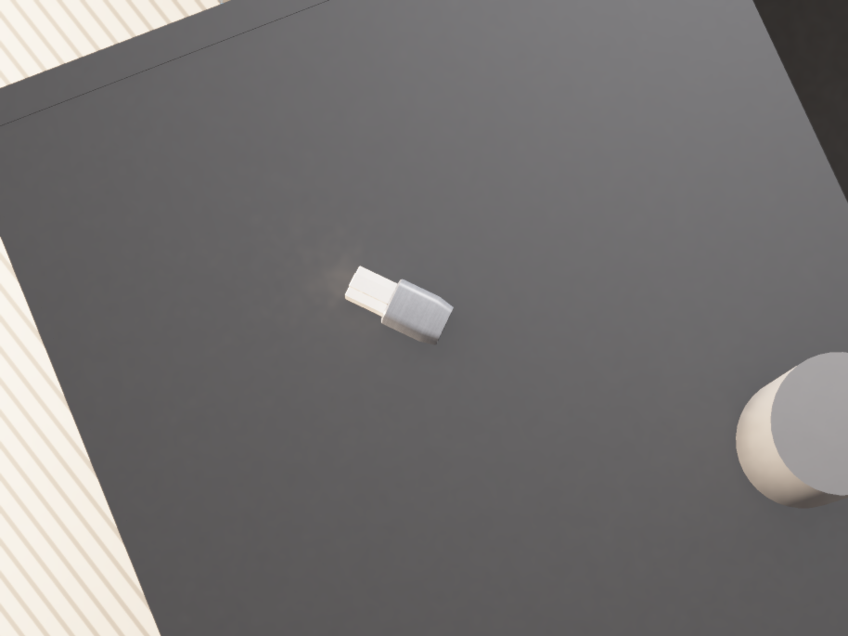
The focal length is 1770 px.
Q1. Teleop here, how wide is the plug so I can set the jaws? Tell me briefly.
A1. Roughly 17 mm.

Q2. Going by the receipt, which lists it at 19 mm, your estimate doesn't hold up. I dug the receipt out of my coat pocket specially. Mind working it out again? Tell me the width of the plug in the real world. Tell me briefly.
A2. 19 mm wide.

